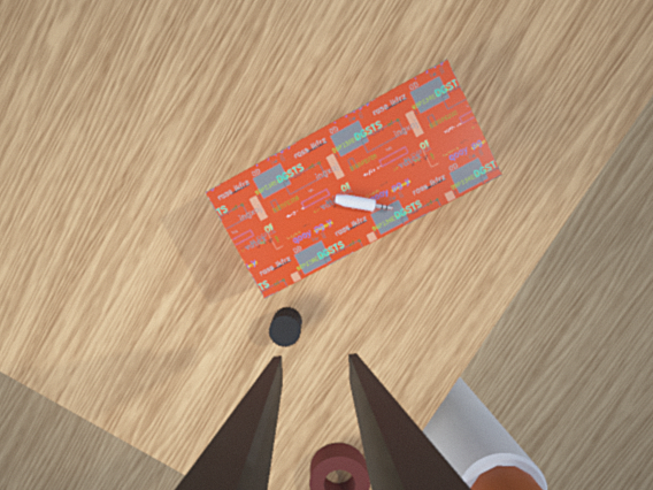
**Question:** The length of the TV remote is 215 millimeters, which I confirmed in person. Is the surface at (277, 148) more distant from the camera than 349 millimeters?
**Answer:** no

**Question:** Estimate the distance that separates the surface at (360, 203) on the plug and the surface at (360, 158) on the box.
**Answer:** 35 millimeters

